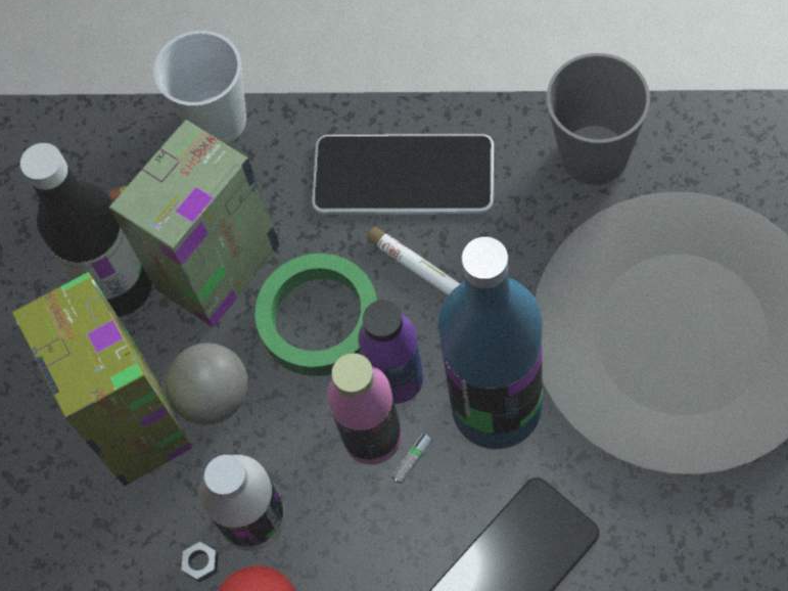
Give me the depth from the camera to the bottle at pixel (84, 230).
About 1.21 meters.
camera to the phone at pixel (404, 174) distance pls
About 1.39 meters.
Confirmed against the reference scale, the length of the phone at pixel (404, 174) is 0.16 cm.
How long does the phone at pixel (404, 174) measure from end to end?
It looks closer to 0.16 meters, so I'd double-check that 0.16 cm.
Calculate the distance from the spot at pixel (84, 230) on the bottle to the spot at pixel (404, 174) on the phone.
About 0.3 meters.
